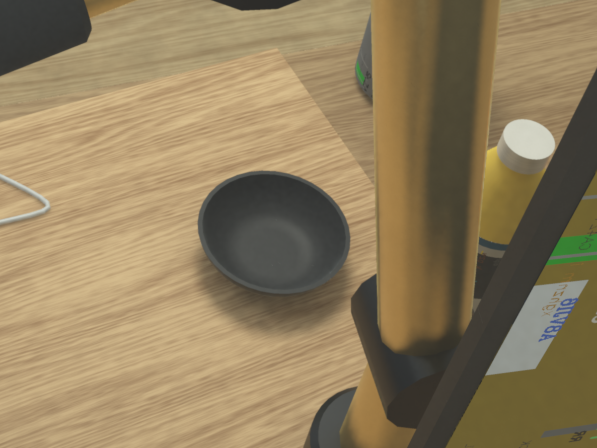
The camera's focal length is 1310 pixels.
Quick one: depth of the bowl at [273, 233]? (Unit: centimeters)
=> 84.9
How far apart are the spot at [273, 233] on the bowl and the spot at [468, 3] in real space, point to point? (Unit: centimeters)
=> 43.5
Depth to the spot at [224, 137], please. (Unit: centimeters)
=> 89.8
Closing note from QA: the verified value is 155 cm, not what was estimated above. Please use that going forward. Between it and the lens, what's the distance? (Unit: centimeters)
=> 155
